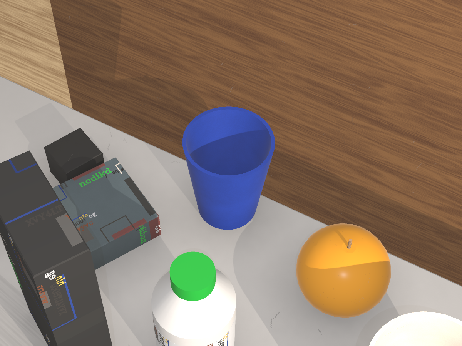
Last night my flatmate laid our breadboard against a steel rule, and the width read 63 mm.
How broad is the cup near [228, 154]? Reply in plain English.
68 mm, roughly.

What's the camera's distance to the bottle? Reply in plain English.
About 533 mm.

